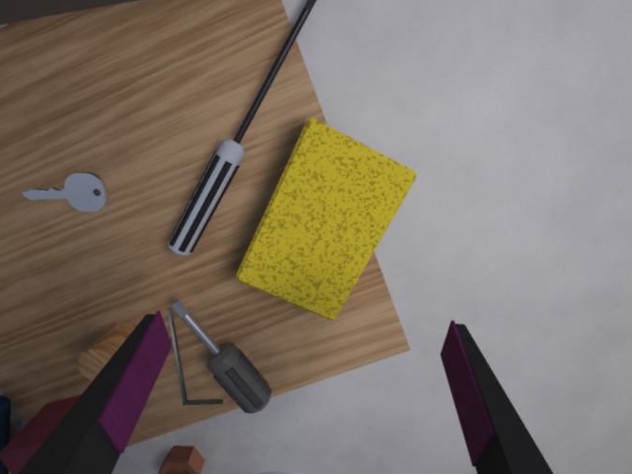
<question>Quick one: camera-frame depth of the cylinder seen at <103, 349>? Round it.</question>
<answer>The depth is 20 cm.</answer>
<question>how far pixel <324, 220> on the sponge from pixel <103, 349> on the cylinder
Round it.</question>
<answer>About 14 cm.</answer>
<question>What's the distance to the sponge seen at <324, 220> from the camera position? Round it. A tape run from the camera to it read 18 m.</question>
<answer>It looks closer to 18 cm, so I'd double-check that 18 m.</answer>
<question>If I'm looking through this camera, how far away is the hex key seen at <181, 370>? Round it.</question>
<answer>24 cm.</answer>
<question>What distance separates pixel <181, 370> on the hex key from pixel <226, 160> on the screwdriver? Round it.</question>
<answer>Somewhere around 14 cm.</answer>
